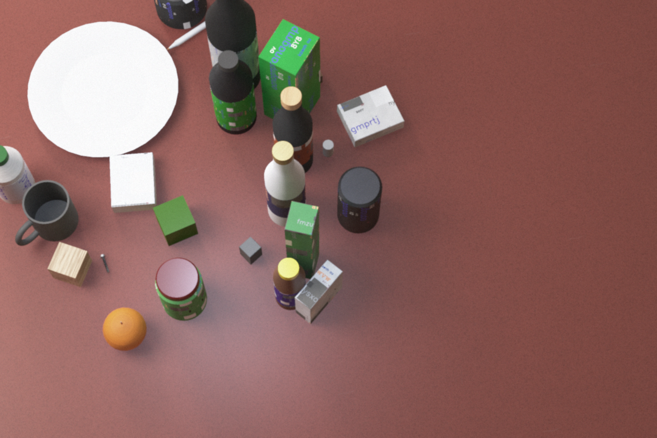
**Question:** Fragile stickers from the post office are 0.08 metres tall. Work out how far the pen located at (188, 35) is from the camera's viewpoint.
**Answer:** Roughly 2.14 metres.

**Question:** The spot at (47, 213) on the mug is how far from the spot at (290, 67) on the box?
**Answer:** Around 0.46 metres, point to point.

